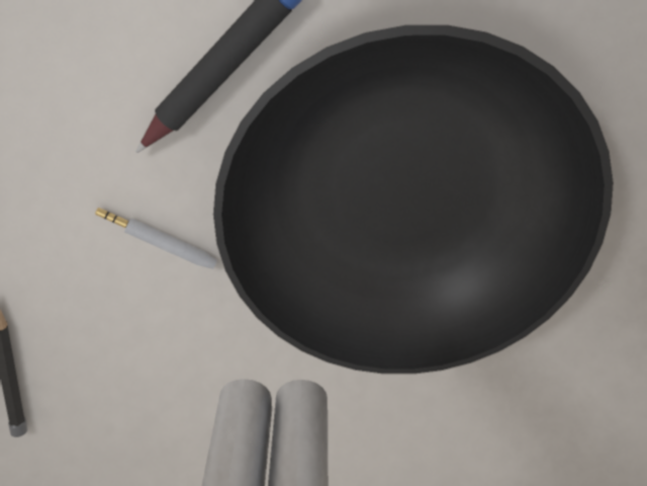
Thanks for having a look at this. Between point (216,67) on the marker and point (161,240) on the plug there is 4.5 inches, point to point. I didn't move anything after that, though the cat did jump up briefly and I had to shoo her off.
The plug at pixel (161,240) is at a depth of 14.2 inches.
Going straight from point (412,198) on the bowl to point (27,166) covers 8.8 inches.
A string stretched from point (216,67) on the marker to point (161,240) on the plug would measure 4.5 inches.
